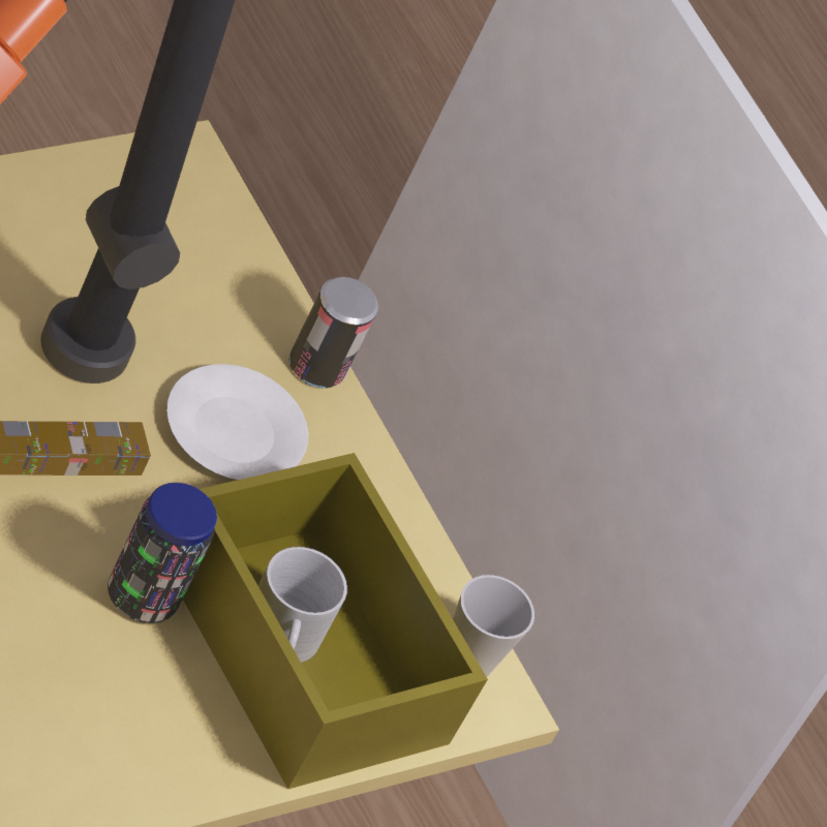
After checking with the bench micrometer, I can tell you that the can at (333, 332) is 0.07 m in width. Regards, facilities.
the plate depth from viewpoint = 4.96 m.
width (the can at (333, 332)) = 0.07 m.
